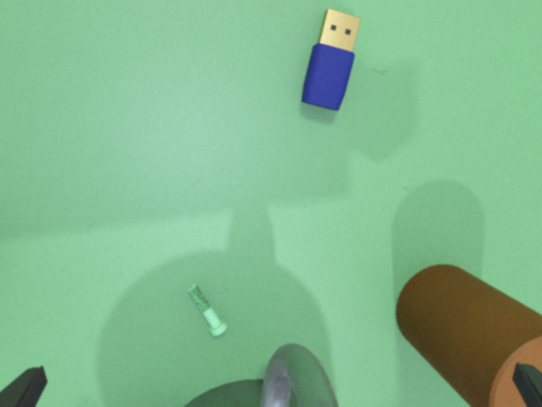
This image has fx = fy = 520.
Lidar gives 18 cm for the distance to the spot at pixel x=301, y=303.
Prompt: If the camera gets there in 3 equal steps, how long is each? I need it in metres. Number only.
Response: 0.06

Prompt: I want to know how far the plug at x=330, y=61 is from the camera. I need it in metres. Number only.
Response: 0.158

